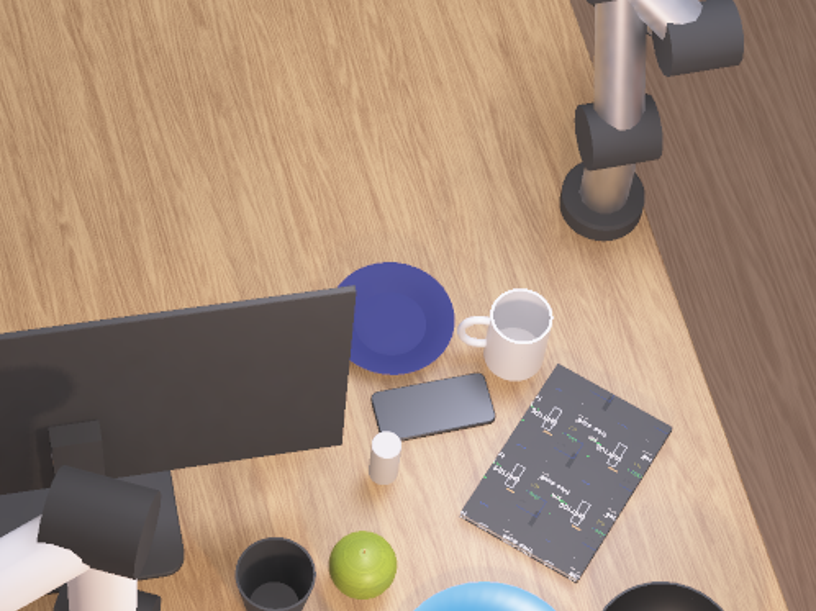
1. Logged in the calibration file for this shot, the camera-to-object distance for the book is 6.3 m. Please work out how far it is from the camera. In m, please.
Along the camera's viewing axis, the book is 6.3 m out.
